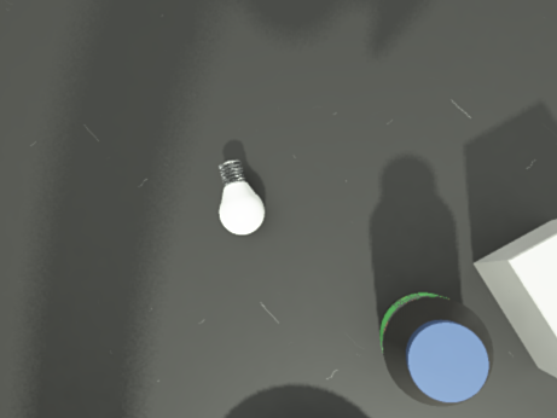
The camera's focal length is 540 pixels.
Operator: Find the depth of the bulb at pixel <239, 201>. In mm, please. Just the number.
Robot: 306
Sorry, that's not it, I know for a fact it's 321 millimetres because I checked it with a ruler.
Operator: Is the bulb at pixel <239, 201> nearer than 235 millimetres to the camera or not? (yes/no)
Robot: no
